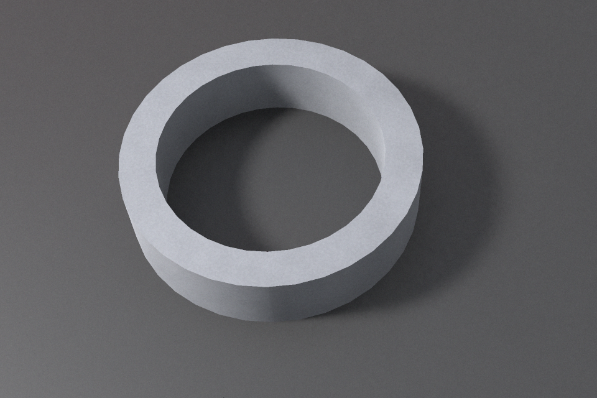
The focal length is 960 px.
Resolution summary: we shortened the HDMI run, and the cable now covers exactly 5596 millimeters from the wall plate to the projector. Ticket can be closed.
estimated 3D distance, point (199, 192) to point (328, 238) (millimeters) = 62
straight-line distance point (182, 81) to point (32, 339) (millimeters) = 101
